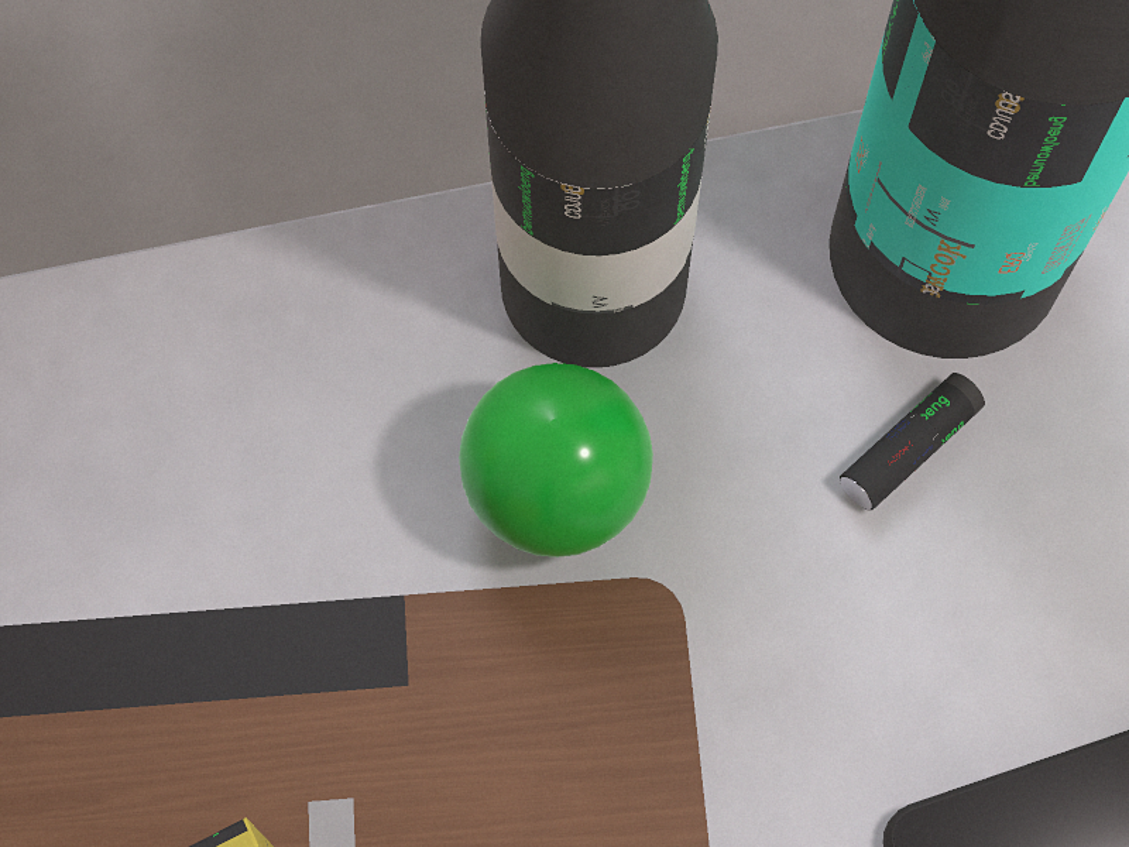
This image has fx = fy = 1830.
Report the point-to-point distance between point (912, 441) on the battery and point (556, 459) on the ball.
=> 117 millimetres
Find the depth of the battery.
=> 552 millimetres
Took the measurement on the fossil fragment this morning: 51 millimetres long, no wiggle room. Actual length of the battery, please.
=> 52 millimetres
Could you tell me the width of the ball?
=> 55 millimetres
